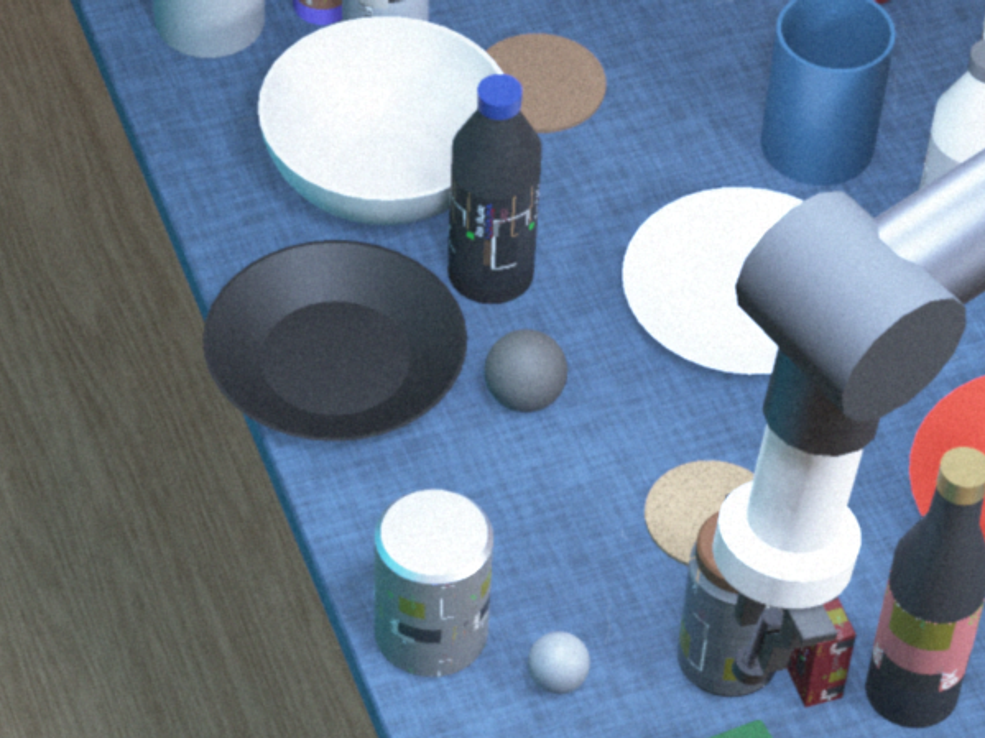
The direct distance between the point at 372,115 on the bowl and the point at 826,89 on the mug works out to 33cm.
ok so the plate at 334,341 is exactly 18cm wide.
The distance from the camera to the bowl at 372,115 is 236cm.
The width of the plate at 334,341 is 18cm.
